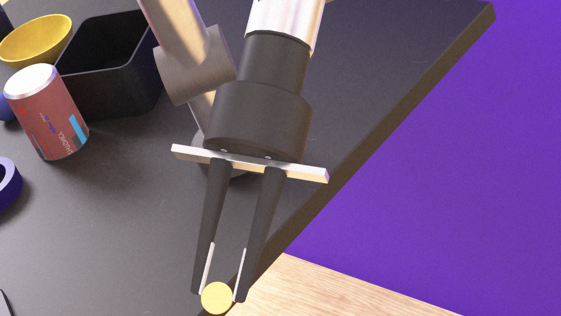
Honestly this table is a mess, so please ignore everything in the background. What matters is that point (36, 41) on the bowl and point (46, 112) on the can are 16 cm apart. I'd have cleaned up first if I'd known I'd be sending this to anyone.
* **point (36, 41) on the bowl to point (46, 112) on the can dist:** 16 cm
